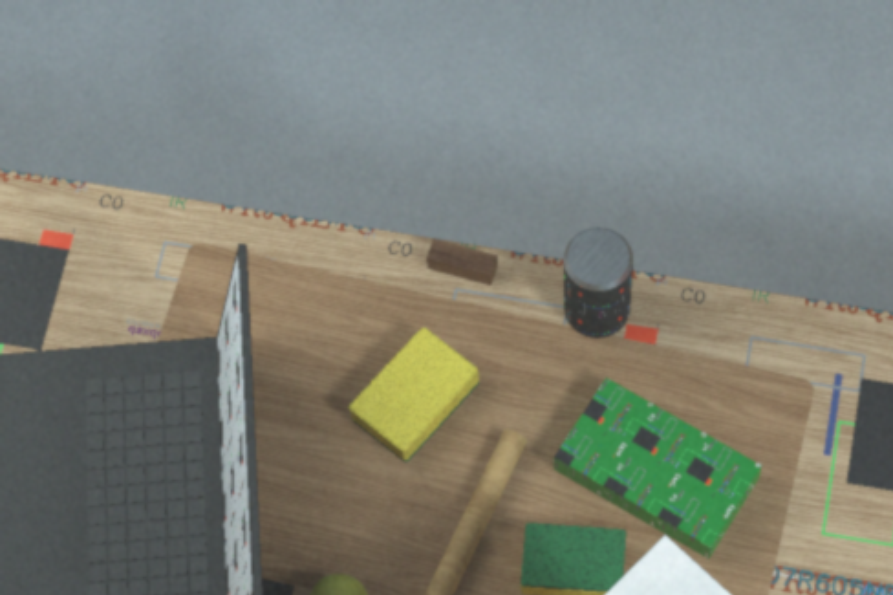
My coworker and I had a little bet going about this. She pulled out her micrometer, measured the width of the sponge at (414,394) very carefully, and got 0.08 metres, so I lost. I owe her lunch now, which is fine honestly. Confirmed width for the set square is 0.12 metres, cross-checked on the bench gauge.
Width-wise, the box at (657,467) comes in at 0.1 metres.
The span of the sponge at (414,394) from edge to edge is 0.08 metres.
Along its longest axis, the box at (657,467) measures 0.18 metres.
